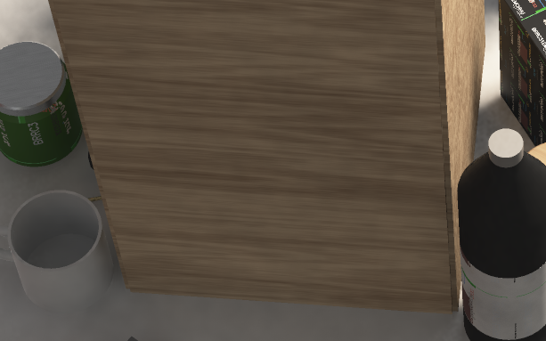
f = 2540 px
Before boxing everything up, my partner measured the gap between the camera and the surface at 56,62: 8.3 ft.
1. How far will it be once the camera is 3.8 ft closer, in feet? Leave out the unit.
4.5
